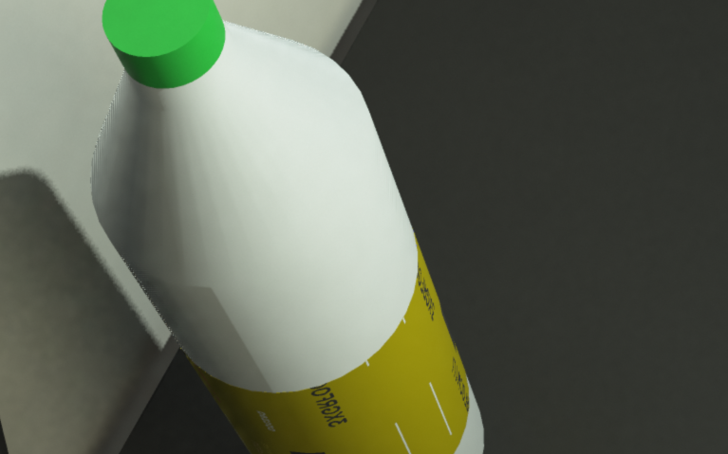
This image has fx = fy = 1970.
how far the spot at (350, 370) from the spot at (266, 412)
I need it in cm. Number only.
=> 3.8
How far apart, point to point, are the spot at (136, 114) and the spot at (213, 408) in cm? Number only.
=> 28.7
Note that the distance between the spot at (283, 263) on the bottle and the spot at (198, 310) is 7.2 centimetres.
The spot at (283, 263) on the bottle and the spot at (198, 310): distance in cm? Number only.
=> 7.2
